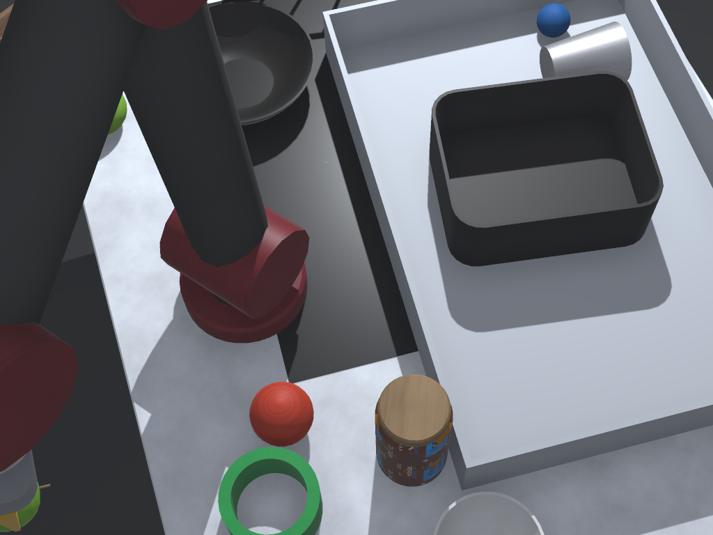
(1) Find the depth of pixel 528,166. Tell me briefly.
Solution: The distance from the camera to pixel 528,166 is 1.24 m.
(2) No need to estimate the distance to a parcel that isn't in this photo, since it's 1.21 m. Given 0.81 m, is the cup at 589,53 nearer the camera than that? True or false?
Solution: false
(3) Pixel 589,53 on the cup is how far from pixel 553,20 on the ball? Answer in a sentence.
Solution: Measured in 3D, the distance from pixel 553,20 on the ball to pixel 589,53 on the cup is 0.09 m.
